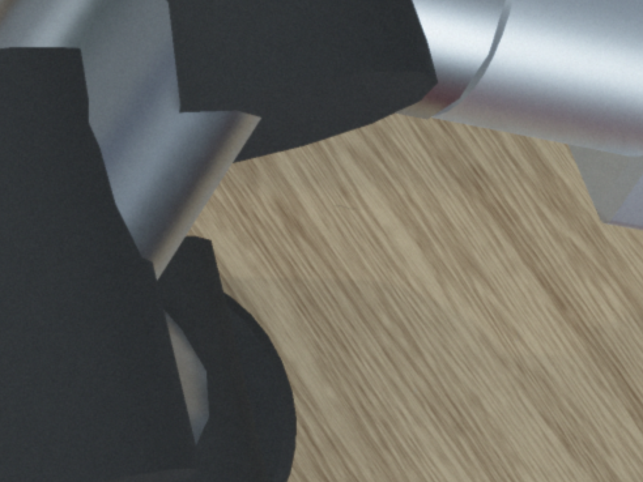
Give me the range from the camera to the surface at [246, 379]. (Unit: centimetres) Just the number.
114.9

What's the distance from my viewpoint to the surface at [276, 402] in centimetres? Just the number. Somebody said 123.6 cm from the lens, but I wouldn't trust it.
114.8

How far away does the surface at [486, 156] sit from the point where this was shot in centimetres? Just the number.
119.5

